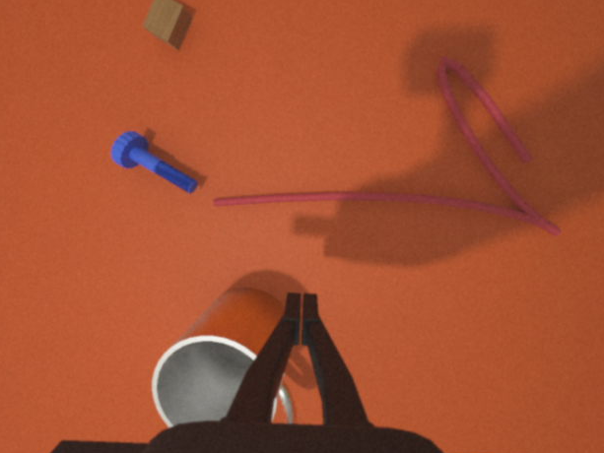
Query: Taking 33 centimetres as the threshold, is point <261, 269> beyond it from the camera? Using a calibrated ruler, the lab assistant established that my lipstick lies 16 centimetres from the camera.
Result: no
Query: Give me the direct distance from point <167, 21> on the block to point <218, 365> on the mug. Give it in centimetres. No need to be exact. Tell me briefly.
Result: Around 27 centimetres.
